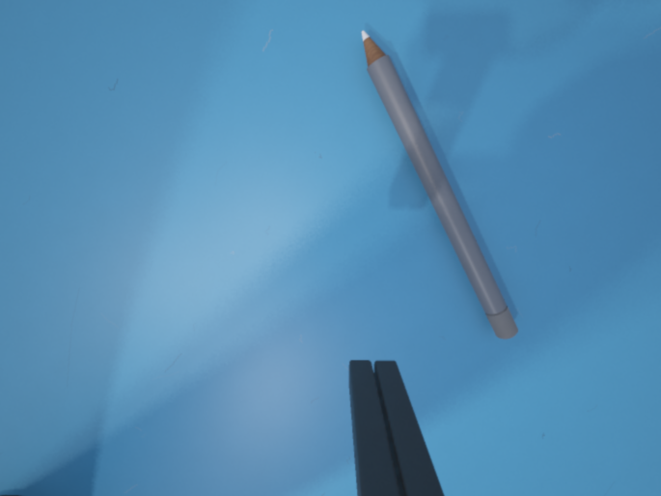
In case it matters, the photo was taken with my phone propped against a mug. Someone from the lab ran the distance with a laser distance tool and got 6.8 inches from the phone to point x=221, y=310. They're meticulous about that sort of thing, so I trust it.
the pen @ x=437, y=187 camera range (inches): 5.7
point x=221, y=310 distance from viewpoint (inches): 6.8
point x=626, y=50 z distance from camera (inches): 5.5
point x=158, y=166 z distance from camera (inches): 6.2
